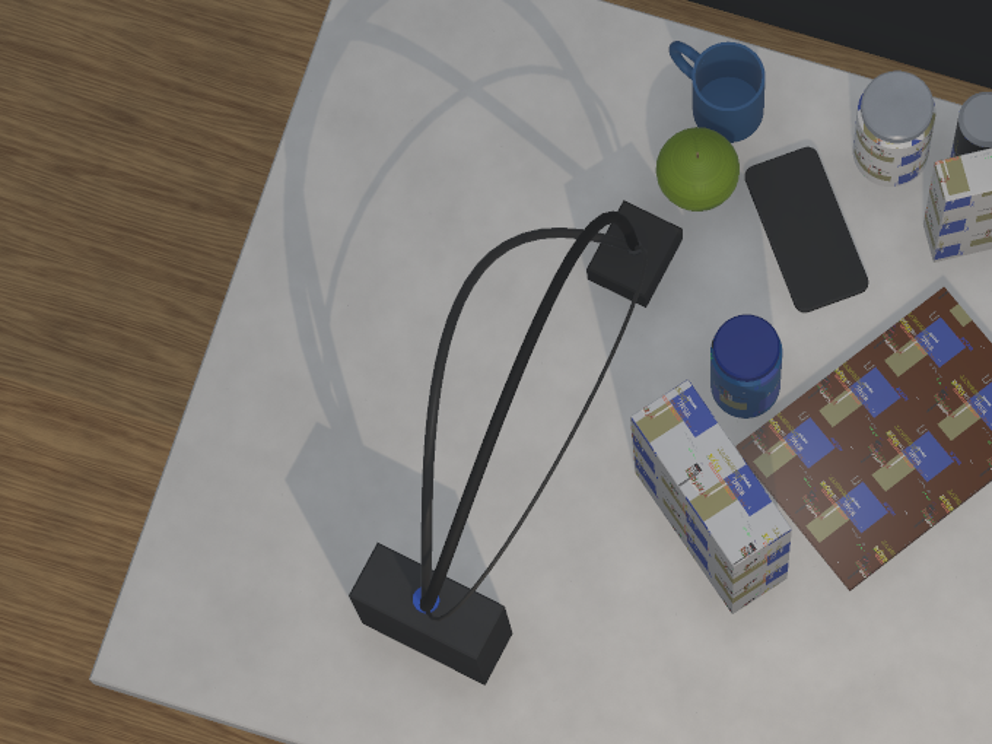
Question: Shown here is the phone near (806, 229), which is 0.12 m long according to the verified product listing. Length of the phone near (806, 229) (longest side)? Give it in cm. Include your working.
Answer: Real size = 12.0 cm (given)
No estimate is needed, so the answer is 12.0 cm.
